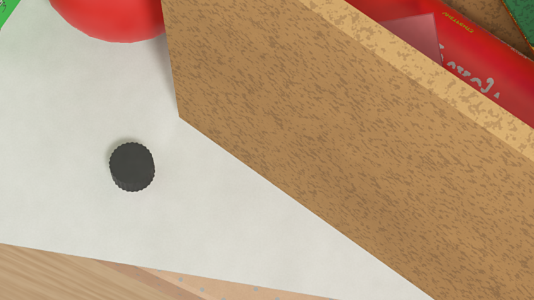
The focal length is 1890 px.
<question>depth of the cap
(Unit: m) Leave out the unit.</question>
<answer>0.864</answer>
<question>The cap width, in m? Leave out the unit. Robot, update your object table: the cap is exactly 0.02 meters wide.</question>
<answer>0.02</answer>
